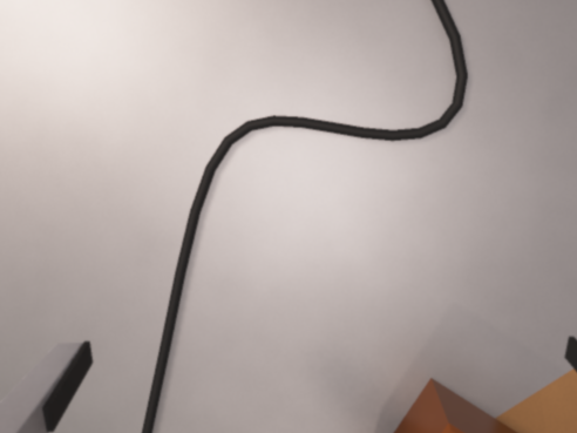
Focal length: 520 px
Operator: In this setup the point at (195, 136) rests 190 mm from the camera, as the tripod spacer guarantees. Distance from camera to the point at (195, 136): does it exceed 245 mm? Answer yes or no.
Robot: No.
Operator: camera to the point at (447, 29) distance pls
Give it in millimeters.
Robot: 173 mm.
